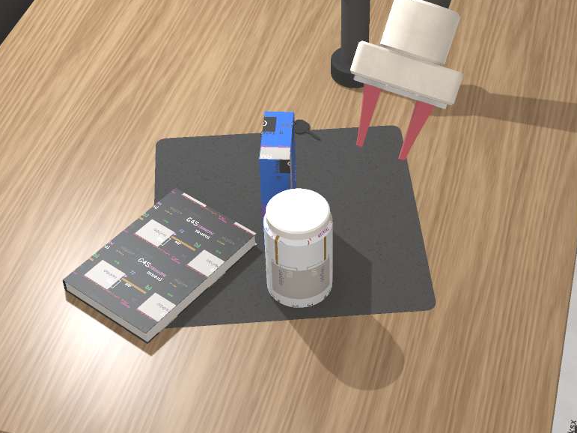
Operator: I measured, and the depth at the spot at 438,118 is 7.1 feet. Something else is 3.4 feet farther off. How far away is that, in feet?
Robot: 10.5
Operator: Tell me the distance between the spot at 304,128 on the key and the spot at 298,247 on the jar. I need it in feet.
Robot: 1.5
